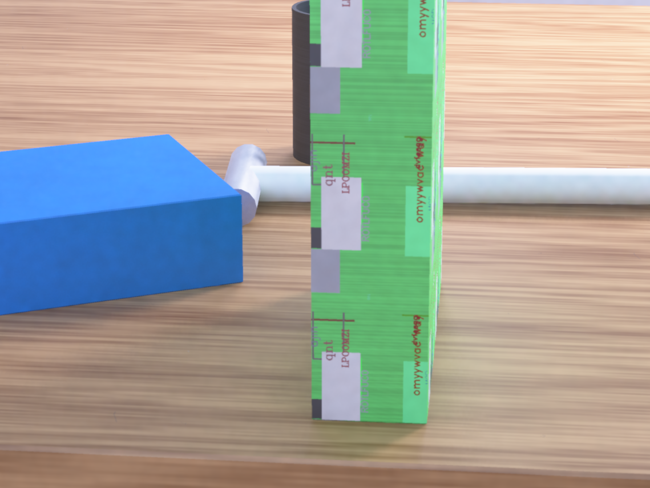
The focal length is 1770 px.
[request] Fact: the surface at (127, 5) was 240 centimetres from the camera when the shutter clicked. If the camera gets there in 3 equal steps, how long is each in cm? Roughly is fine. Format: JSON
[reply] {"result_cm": 80}
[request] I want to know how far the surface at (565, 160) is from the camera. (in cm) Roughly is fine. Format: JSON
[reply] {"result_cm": 169}
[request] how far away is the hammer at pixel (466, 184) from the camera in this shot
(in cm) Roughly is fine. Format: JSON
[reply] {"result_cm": 154}
